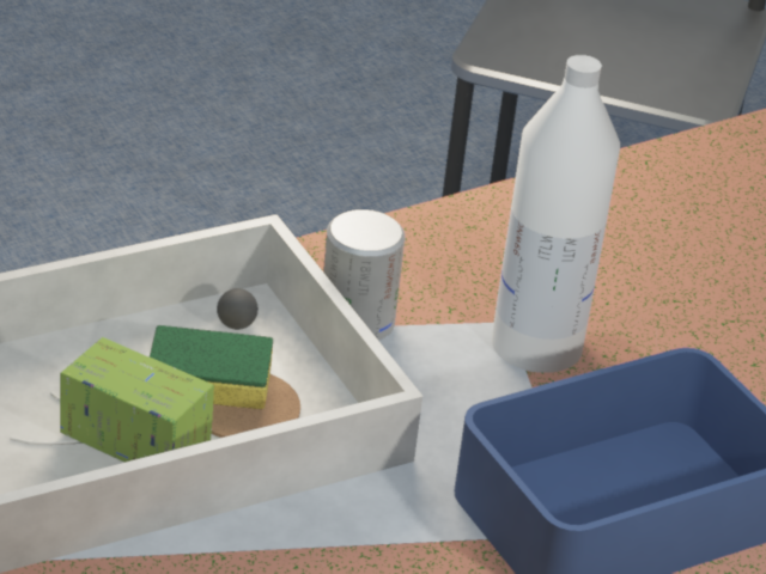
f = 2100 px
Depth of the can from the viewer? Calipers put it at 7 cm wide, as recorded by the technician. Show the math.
Actual size ≈ 7.0 cm, as given
Edge pixels: (323, 269), (400, 278)
Size in pixels = √((400 - 323)² + (278 - 269)²) = 78 px
Distance from the camera = focal length · actual size / size in pixels = 2100 · 7.0 / 78 = 188.5 cm
